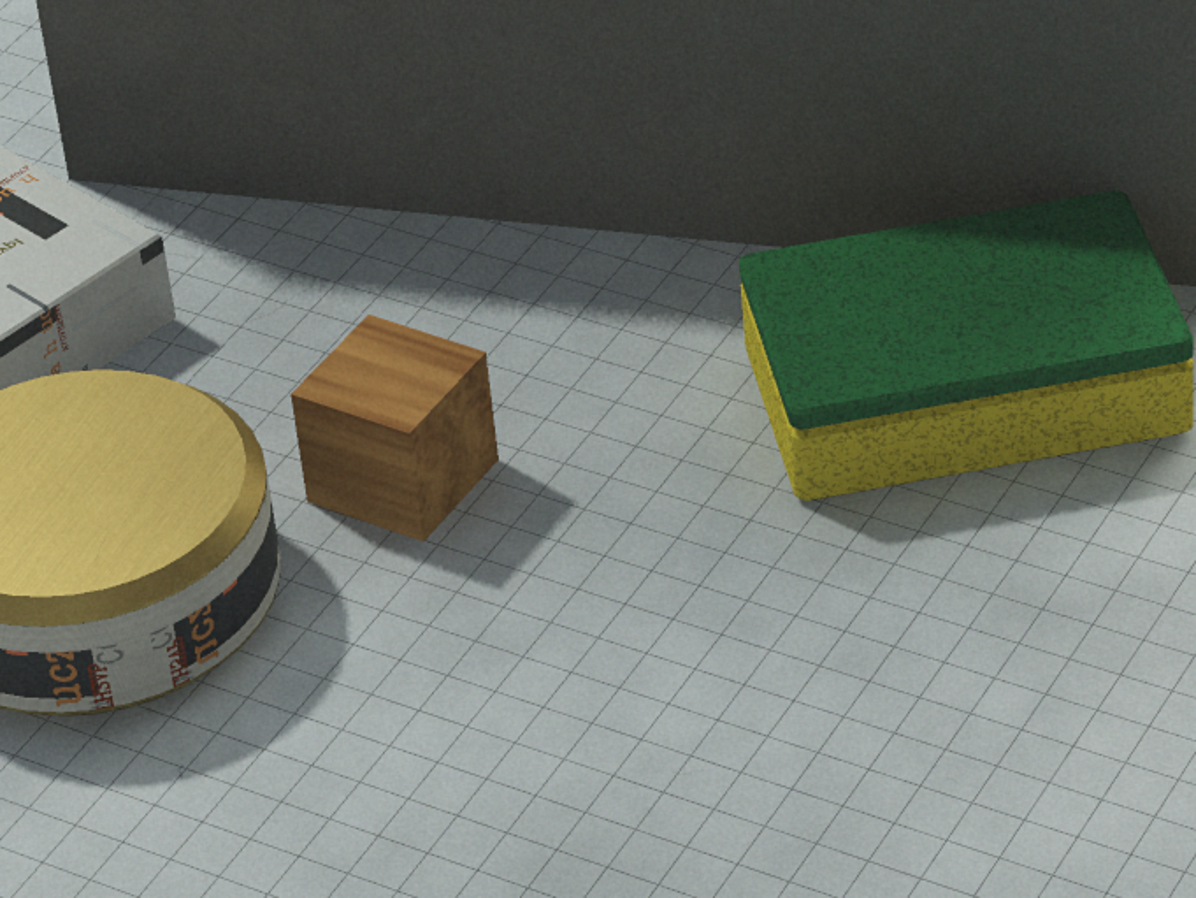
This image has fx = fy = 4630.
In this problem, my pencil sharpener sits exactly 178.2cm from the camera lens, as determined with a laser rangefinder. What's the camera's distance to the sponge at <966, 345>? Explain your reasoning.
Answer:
Actual size ≈ 9.8 cm
Endpoints: (757, 381), (1177, 305)
Size in pixels = √((1177 - 757)² + (381 - 305)²) = 427 px
Depth = focal length · actual size / size in pixels = 4630 · 9.8 / 427 = 106.3 cm
